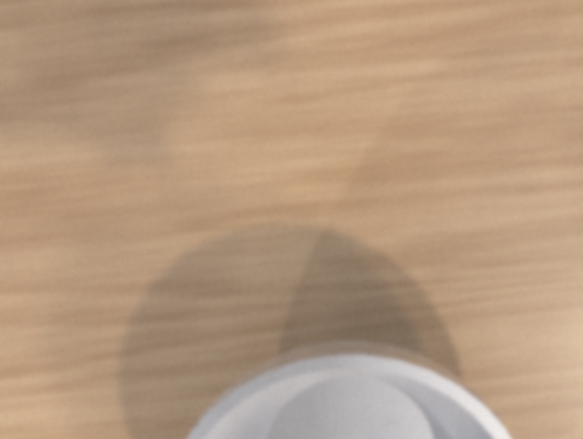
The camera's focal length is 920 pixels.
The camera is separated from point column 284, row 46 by 213 mm.
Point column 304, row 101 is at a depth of 217 mm.
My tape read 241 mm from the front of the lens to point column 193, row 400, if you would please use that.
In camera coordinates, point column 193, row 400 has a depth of 241 mm.
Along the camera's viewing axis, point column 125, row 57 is 217 mm out.
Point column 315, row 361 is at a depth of 198 mm.
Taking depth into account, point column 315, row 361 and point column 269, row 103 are 61 mm apart.
